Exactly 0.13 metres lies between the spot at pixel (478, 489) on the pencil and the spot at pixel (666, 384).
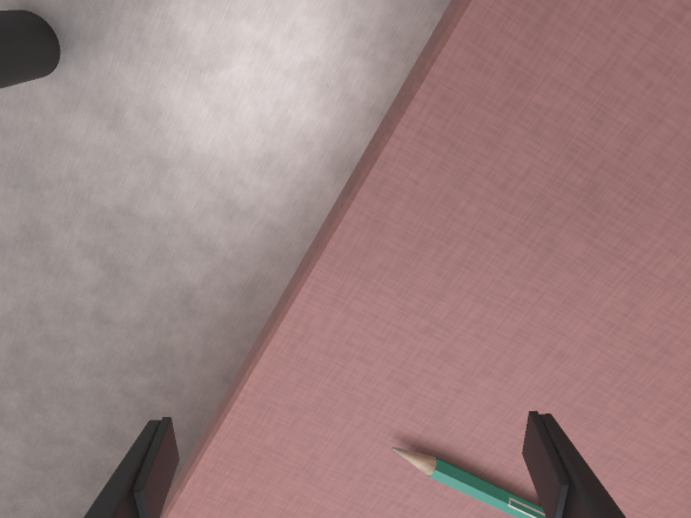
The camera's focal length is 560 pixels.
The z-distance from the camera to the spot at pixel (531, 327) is 0.317 metres.
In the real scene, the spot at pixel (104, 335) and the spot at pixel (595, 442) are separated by 1.235 metres, point to point.
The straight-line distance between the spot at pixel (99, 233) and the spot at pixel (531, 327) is 1.119 metres.
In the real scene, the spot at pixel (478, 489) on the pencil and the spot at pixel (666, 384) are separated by 0.13 metres, point to point.
